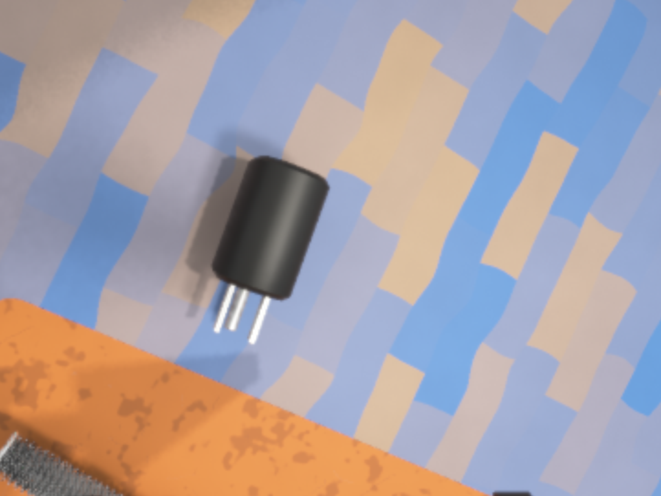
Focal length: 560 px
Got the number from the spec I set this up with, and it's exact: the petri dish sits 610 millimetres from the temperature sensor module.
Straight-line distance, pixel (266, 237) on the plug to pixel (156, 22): 89 millimetres.
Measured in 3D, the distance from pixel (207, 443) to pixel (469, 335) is 117 millimetres.
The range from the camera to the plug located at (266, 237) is 180 millimetres.
